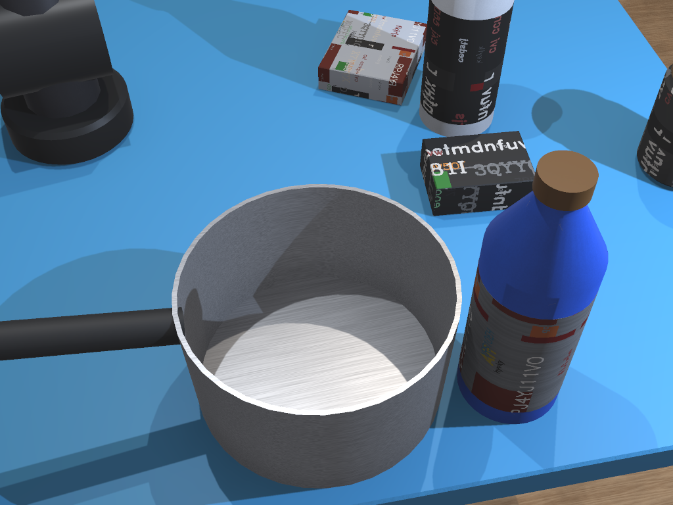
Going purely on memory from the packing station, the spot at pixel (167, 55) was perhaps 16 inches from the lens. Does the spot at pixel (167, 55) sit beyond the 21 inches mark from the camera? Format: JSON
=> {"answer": true}
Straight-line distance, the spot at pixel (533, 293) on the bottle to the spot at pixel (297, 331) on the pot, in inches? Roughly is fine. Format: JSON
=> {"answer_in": 8}
